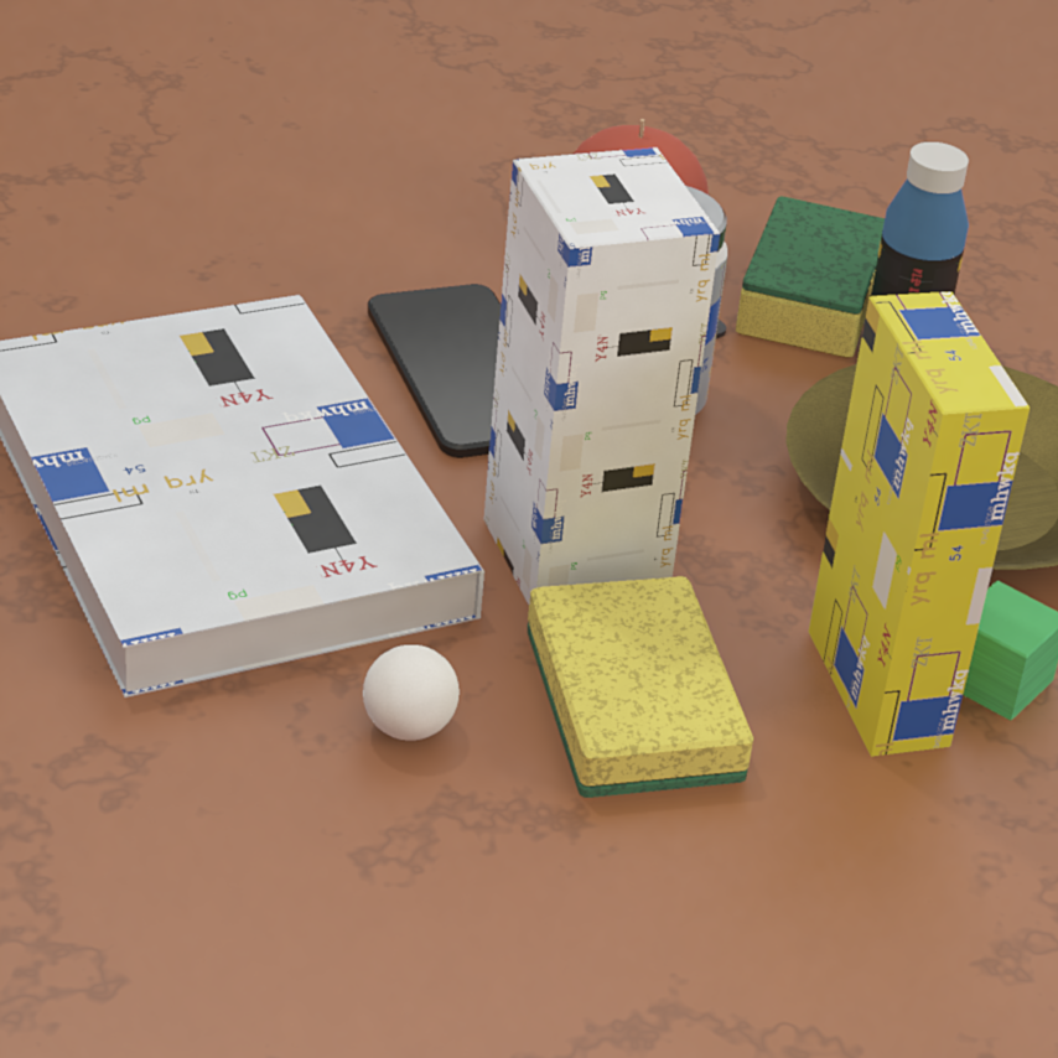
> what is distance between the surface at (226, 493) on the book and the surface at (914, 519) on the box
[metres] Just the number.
0.325
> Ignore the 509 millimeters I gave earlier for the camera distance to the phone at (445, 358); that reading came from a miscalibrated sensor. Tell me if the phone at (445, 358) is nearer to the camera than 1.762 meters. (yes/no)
Yes
